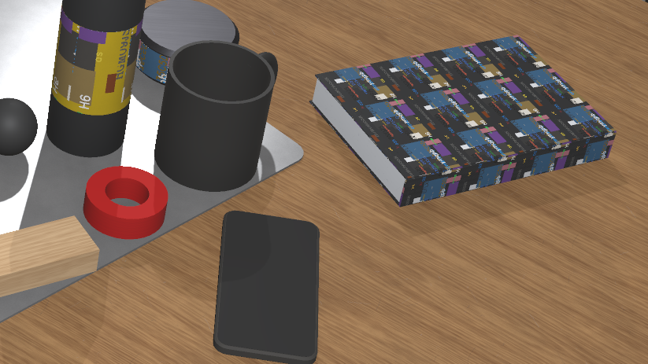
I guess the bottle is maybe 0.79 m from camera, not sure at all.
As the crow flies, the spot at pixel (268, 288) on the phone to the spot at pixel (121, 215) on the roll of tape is 0.12 m.
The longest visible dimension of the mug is 0.11 m.
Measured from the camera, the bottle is 1.4 m away.
